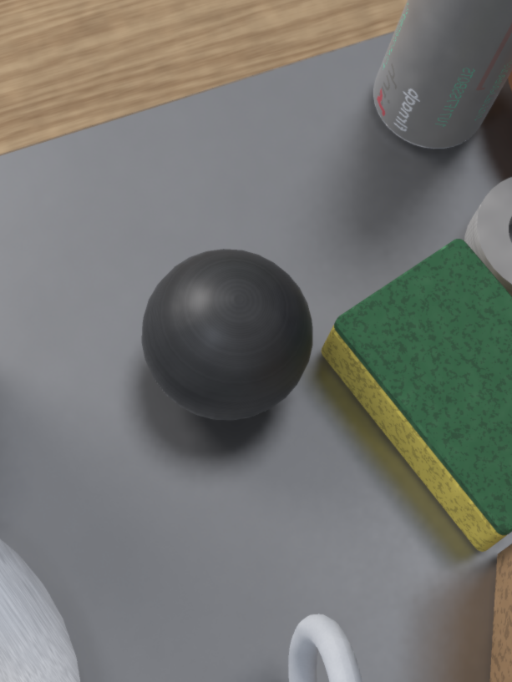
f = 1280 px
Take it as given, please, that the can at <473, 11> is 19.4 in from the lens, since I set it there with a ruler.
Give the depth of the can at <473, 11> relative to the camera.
The distance between the lens and the can at <473, 11> is 19.4 in.

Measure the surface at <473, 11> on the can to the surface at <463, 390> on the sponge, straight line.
The straight-line distance between the surface at <473, 11> on the can and the surface at <463, 390> on the sponge is 5.8 in.

